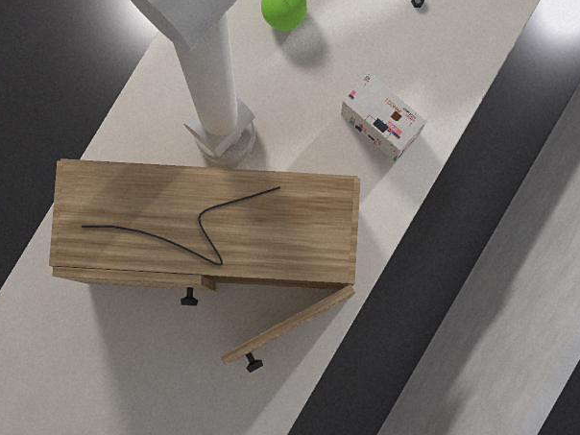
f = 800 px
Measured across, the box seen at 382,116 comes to 0.09 m.
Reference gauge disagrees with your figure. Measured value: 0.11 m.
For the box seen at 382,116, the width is 0.11 m.
